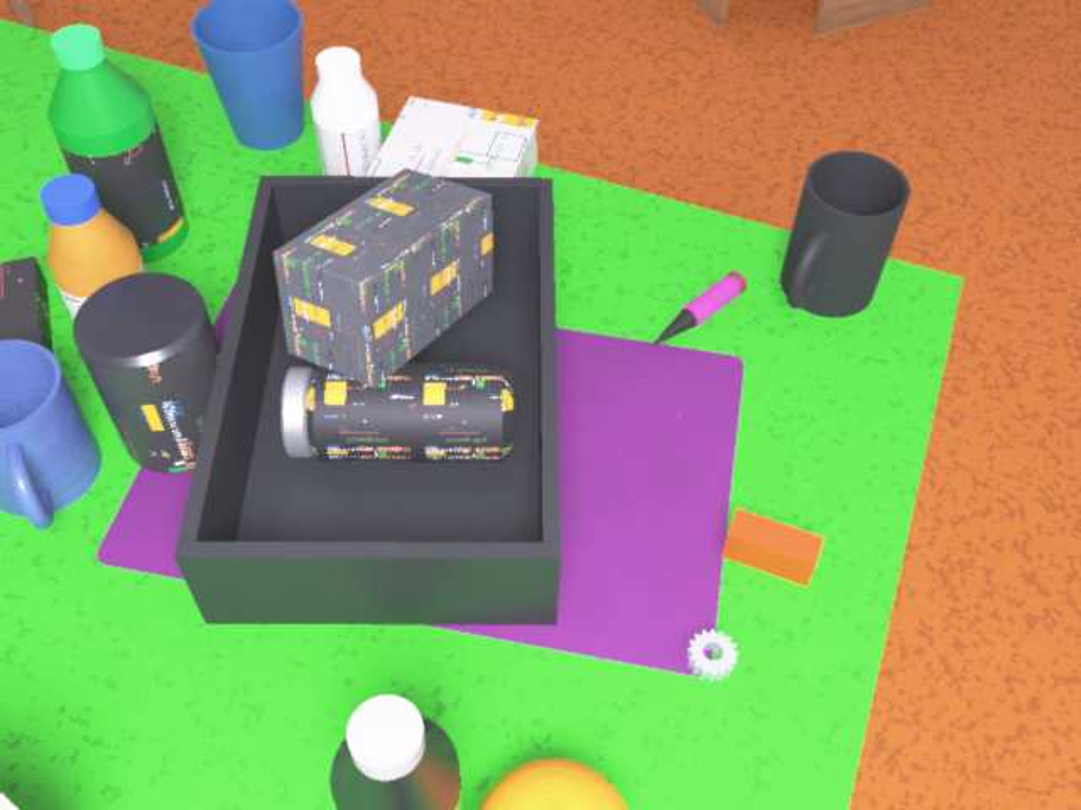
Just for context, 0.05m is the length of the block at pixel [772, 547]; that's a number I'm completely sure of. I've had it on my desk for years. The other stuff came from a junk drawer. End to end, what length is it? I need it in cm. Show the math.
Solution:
Real size ≈ 5.0 cm (your figure)
Answer: 5.0 cm
